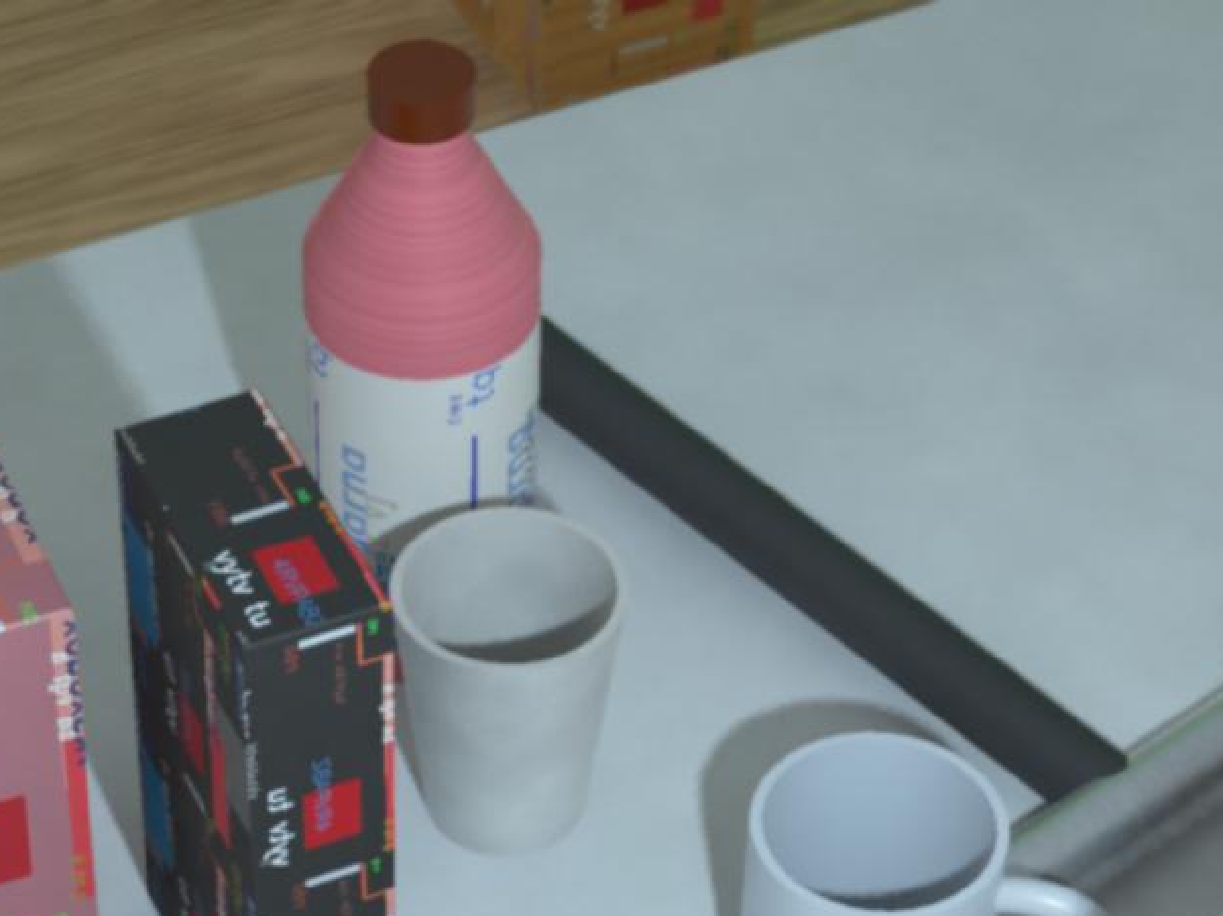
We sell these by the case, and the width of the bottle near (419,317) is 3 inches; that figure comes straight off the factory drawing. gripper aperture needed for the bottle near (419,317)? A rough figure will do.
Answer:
3 inches wide.
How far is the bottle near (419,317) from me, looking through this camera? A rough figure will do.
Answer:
53 inches from the camera.
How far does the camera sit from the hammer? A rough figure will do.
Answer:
The depth is 57 inches.
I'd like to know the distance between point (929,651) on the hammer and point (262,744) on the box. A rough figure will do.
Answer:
It comes to 12 inches.
